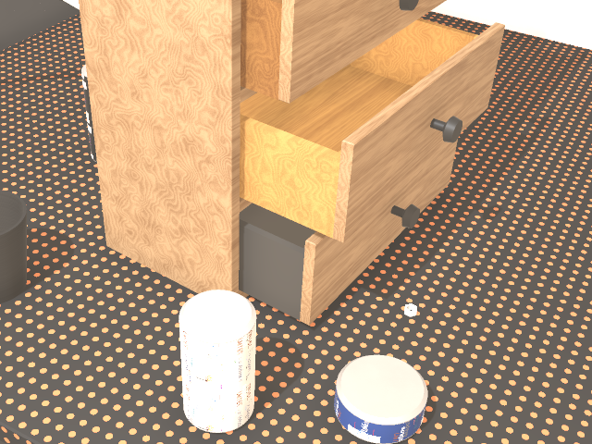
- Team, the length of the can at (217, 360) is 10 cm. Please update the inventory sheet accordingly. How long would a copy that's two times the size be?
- 20 cm
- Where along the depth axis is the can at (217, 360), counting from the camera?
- 51.6 cm
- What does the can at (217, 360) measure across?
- 4.8 cm
